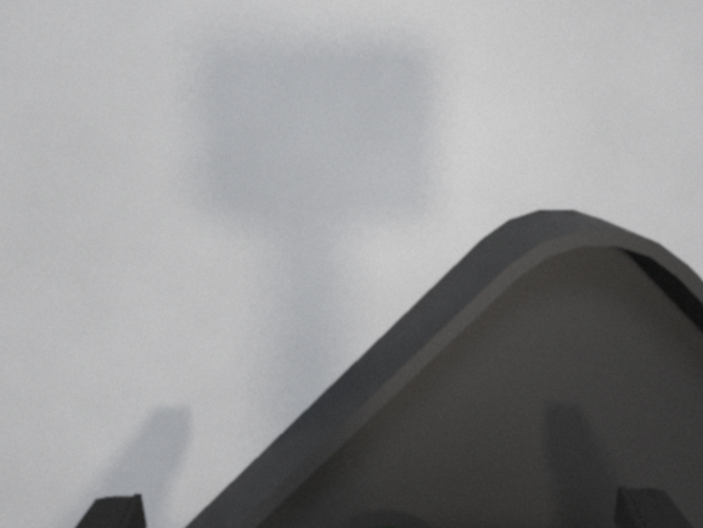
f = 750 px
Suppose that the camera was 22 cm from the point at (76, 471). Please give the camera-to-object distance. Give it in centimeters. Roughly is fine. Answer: 22 cm from the camera.
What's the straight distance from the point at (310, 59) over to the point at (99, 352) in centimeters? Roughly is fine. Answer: I get 10 cm.
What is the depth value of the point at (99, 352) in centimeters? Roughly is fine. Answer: The camera is 21 cm from the point at (99, 352).
